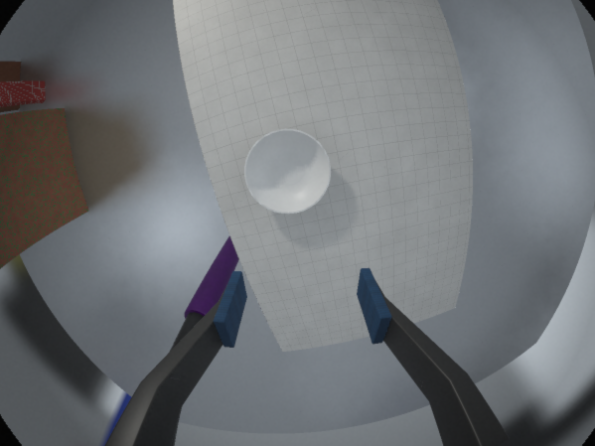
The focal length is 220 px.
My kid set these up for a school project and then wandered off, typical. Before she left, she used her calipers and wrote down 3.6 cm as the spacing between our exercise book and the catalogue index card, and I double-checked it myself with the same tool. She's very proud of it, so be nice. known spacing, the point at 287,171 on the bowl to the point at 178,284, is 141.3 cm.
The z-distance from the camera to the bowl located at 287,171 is 41.7 cm.
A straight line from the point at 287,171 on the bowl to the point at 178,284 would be 141.3 cm long.
